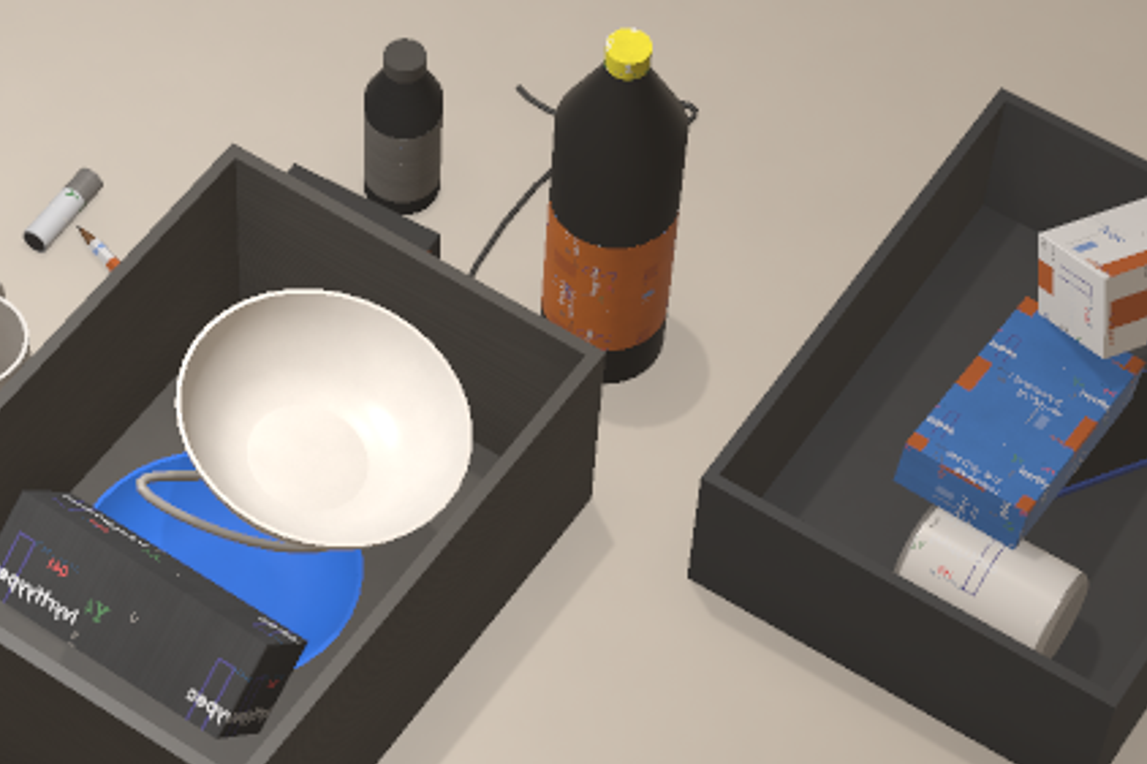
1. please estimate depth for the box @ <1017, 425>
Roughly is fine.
2.5 m
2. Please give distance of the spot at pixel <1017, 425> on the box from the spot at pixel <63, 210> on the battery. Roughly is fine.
0.7 m
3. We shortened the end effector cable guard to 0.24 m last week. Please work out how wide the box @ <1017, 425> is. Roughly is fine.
0.1 m
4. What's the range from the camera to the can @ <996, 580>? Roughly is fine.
2.5 m
